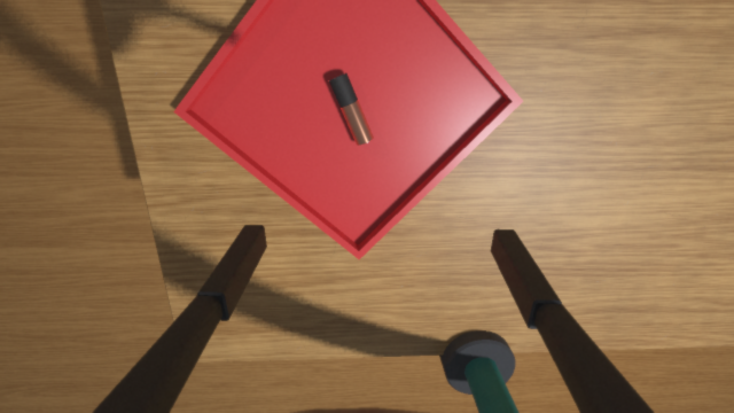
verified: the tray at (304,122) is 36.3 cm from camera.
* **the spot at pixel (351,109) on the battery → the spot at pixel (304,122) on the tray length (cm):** 5.1
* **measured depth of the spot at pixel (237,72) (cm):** 34.4
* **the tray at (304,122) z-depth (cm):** 36.3
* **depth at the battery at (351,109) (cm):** 34.3
